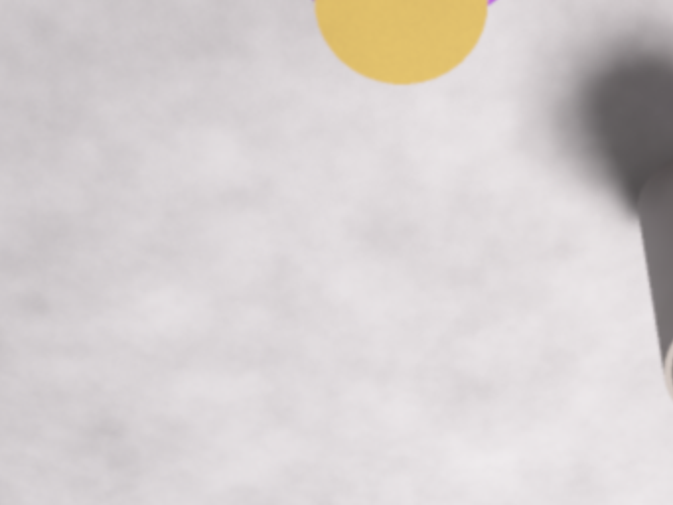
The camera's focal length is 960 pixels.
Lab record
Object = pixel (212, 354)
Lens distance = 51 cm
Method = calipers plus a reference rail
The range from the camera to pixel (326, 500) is 58 cm.
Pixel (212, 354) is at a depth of 51 cm.
